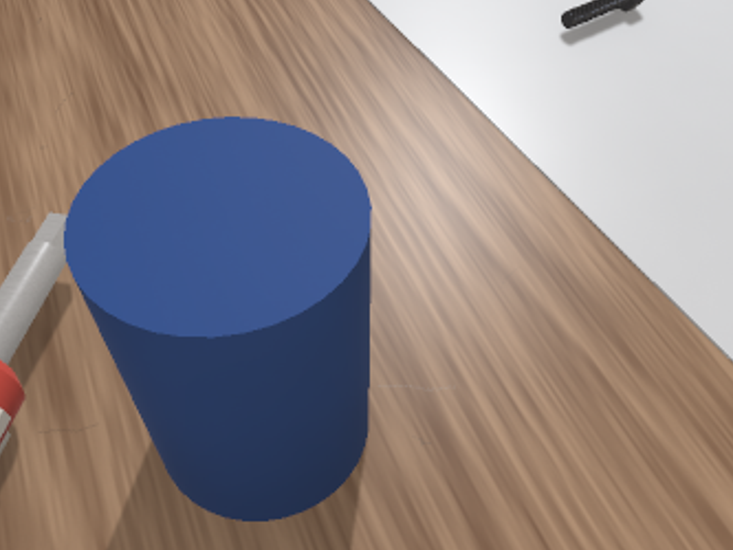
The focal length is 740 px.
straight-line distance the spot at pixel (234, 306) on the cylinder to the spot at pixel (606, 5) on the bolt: 21.1 cm
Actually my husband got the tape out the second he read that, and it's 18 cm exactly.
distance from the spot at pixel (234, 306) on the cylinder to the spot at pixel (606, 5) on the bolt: 18 cm
